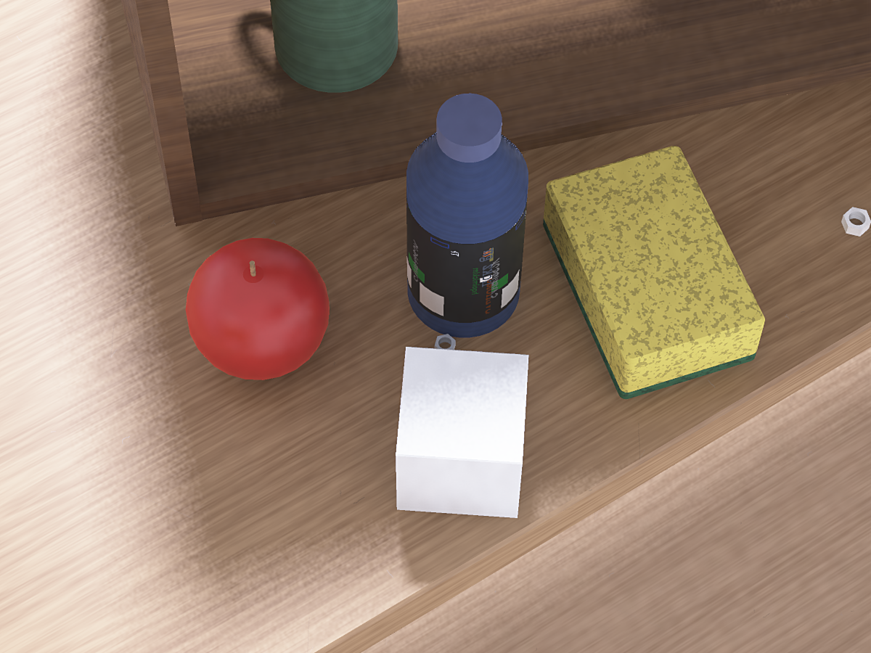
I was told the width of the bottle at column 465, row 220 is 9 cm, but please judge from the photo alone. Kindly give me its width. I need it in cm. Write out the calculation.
Distance ≈ 103.1 cm
Endpoints: (406, 215), (525, 215)
Apparent size = 525 - 406 = 119 px
Focal length ≈ 2140 px
True size = distance × apparent size / focal length = 103.1 × 119 / 2140 = 5.7 cm
